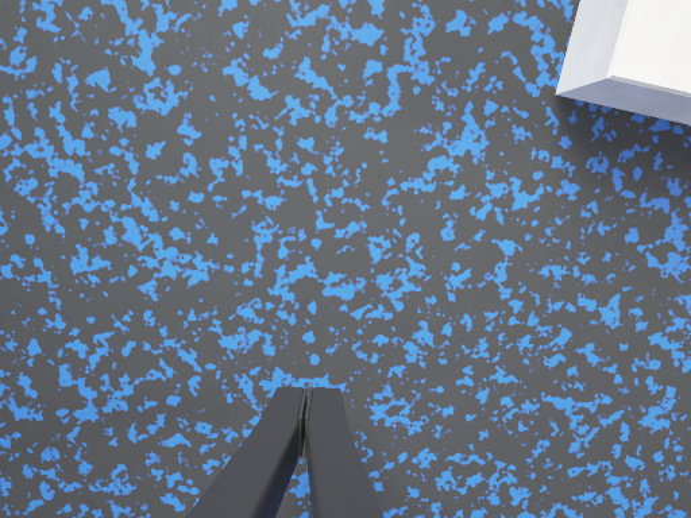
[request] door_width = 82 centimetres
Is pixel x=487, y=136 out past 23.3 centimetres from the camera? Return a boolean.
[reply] false
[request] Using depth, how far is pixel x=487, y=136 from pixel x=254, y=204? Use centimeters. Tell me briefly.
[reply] The distance is about 7 centimetres.
